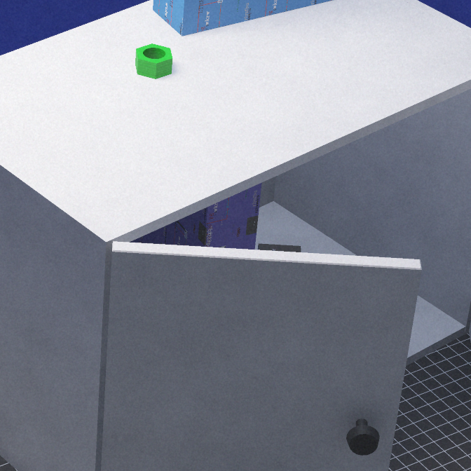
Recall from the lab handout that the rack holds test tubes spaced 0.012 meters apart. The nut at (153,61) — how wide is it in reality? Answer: 0.03 meters
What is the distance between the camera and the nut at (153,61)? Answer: 1.79 meters
